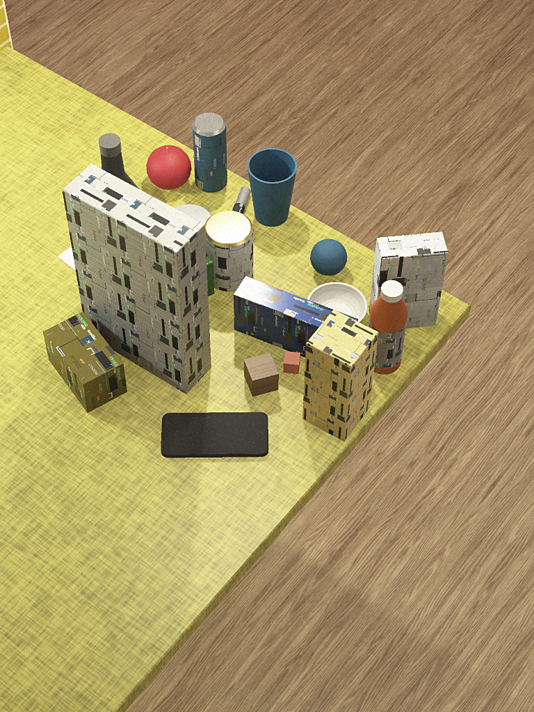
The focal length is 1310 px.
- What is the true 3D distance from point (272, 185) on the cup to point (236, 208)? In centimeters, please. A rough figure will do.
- About 11 cm
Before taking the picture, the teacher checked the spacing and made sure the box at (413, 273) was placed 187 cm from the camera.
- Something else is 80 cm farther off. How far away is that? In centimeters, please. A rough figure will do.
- 267 cm
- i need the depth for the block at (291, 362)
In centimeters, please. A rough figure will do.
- About 190 cm
